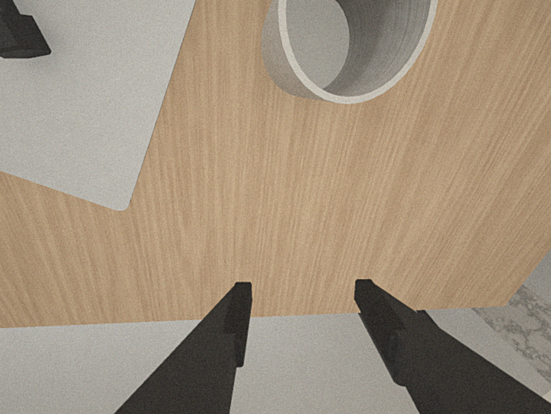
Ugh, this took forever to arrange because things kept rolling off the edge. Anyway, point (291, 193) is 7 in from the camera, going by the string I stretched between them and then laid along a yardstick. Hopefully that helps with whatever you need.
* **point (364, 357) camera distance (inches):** 69
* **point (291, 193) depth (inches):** 7
